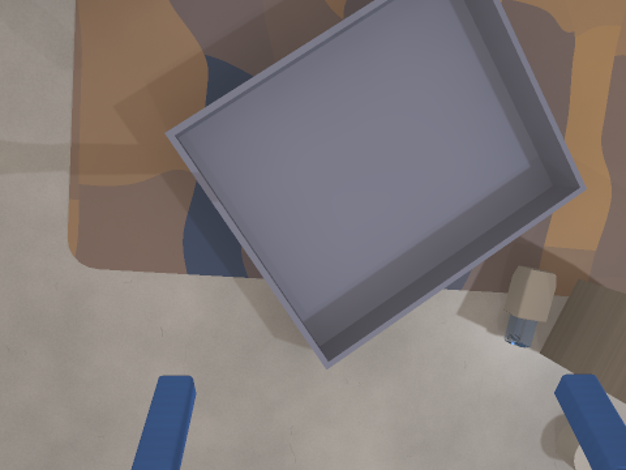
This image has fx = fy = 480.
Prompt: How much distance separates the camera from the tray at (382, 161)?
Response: 9 inches.

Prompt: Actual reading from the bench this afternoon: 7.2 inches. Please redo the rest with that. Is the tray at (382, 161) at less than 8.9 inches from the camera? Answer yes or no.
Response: Yes.

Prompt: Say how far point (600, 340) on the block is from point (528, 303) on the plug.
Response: 1.1 inches.

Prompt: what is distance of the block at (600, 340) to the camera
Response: 7.4 inches.

